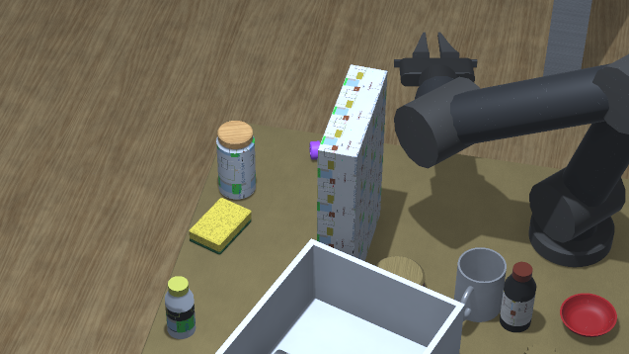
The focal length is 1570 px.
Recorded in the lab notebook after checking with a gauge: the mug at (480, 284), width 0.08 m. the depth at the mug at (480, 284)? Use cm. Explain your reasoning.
Real size = 8.0 cm (your figure)
Edge pixels: (456, 282), (502, 287)
Size in the image = √((502 - 456)² + (287 - 282)²) = 46 px
Distance from the camera = focal length × real size / size in the image = 1570 × 8.0 / 46 = 273.0 cm
